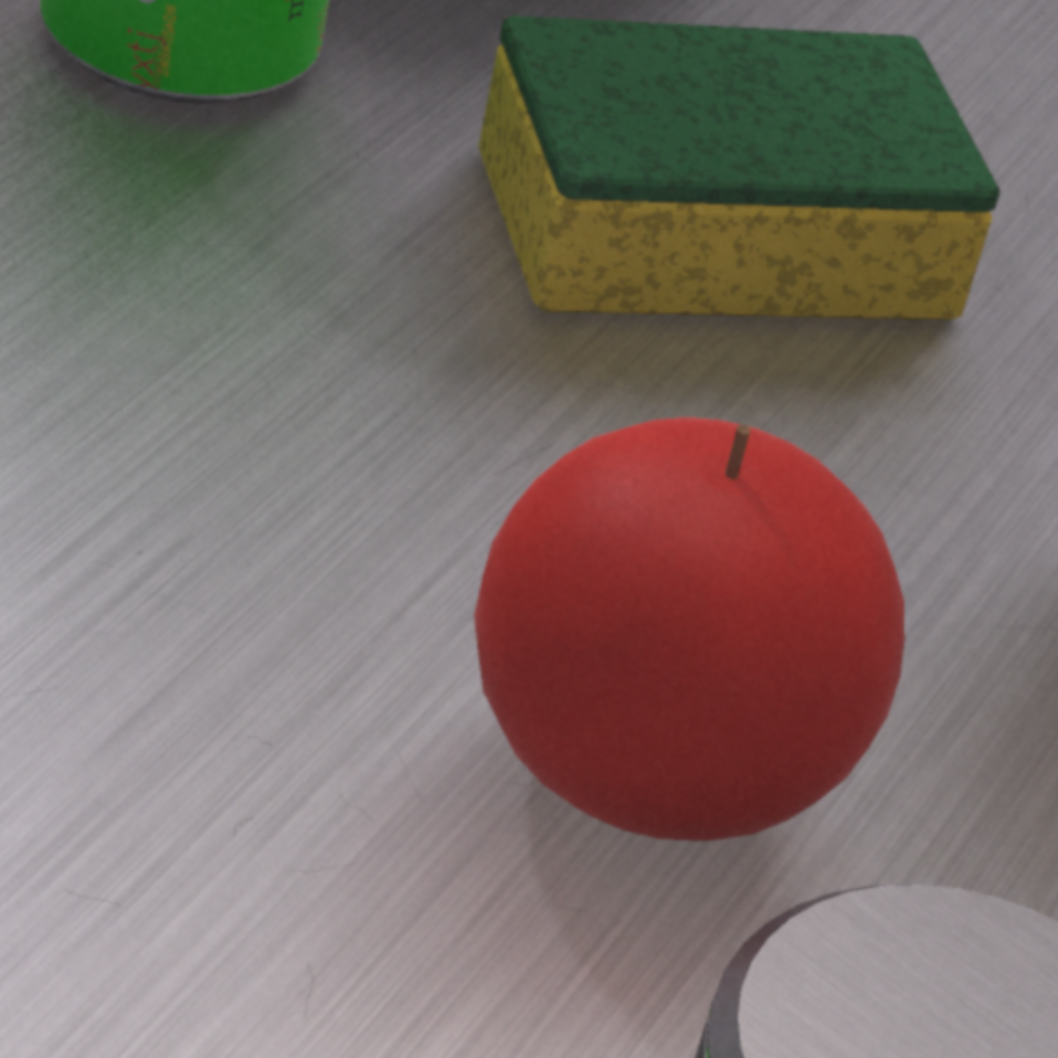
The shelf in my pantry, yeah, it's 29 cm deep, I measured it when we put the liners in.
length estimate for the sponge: 12 cm
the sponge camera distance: 76 cm
